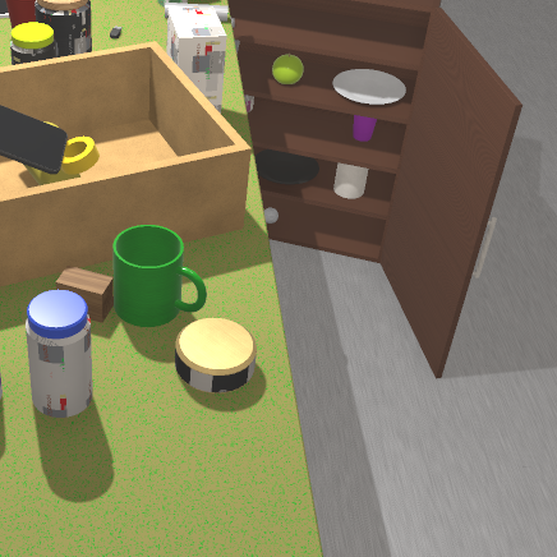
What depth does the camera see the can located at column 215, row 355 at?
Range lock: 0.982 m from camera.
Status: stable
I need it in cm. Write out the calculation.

Distance from the camera ≈ 98.2 cm (your figure)
So the depth is 98.2 cm.
